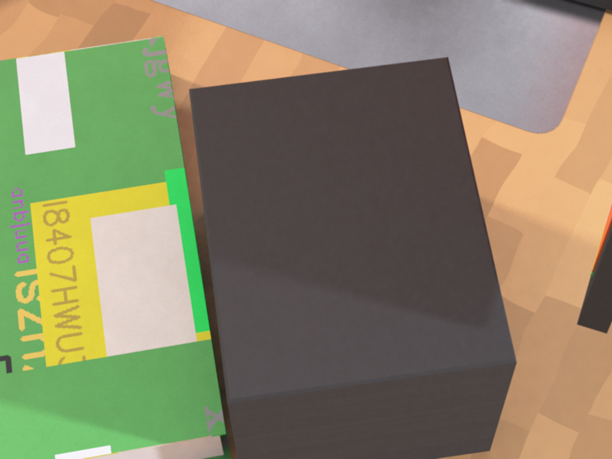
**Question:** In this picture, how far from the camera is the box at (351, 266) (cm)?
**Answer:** 39.5 centimetres.

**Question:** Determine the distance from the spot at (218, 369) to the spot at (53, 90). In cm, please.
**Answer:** 11 centimetres.

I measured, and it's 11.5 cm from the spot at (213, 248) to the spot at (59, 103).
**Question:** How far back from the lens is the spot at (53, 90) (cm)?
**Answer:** 50 centimetres.

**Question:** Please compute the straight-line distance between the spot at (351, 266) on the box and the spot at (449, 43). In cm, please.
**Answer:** 15.7 centimetres.

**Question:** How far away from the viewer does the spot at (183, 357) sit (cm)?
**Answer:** 45.2 centimetres.

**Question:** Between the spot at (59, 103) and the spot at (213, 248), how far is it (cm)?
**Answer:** 11.5 centimetres.

